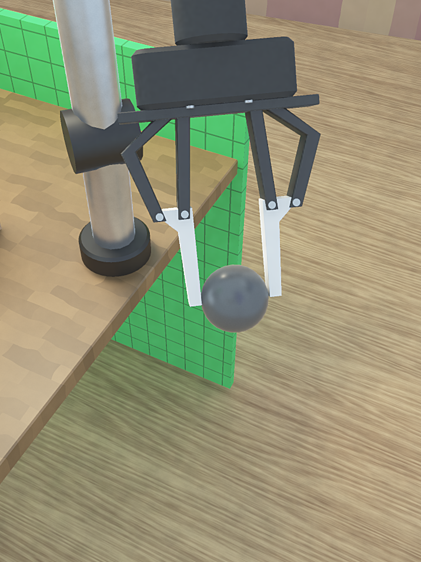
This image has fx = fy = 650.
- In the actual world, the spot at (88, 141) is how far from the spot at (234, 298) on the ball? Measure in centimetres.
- Around 39.7 centimeters, point to point.
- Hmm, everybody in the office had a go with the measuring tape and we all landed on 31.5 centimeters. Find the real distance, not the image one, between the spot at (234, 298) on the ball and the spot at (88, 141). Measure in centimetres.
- Straight line: 31.5 centimeters.
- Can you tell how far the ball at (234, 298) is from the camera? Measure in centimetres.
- It's 30.6 centimeters away.
